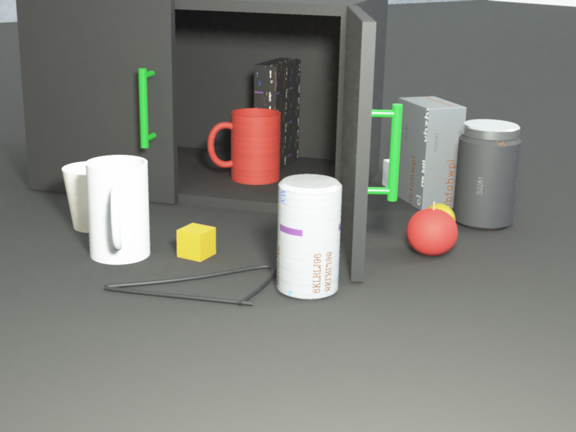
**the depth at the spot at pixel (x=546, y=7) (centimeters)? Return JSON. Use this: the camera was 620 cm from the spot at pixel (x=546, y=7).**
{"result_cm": 620}

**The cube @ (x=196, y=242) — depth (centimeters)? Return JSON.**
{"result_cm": 114.9}

